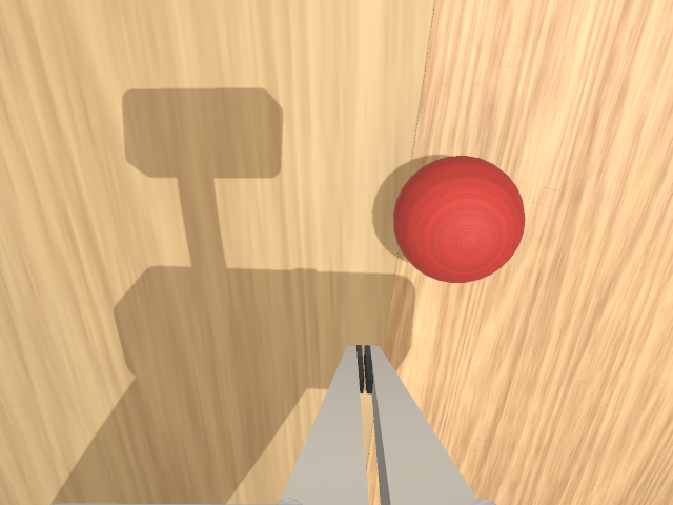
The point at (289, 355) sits 27 centimeters from the camera.
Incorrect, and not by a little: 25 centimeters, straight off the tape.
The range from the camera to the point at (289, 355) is 25 centimeters.
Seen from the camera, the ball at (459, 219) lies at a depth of 16 centimeters.
